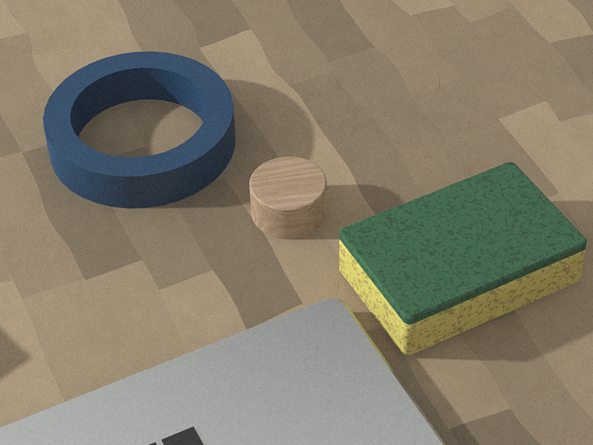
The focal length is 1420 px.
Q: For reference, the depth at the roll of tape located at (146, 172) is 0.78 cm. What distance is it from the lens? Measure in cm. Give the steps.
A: 0.78 cm can't be right, so I'll go by the picture.
True size: about 10.3 cm
Opposite edges: (47, 143), (233, 116)
Size in the image = sqrt((233 - 47)^2 + (143 - 116)^2) = 188 px
Depth = focal length * true size / size in the image = 1420 * 10.3 / 188 = 77.8 cm
